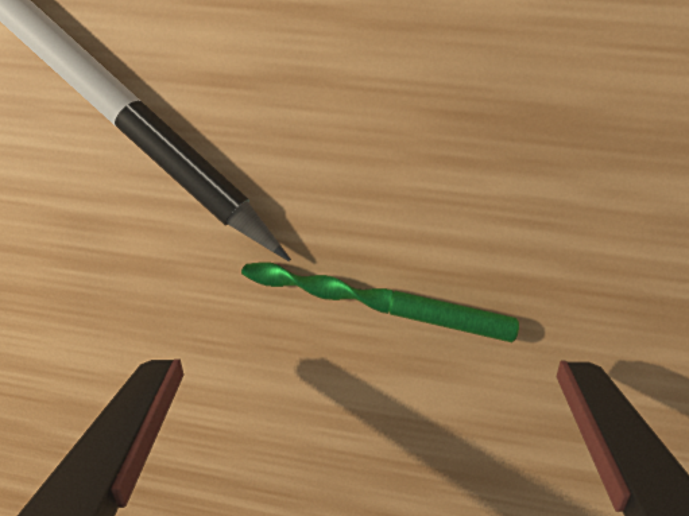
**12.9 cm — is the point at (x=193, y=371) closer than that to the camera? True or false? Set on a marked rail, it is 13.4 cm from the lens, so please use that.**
False

